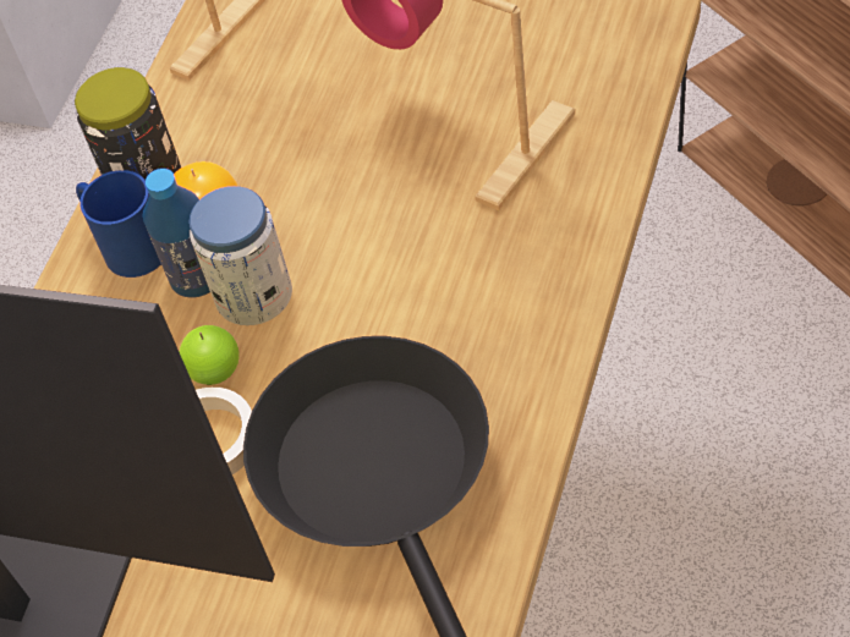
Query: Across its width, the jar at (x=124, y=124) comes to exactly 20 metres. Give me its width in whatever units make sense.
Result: I think there's been a mix-up: it looks like 0.09 metres, not 20 metres.
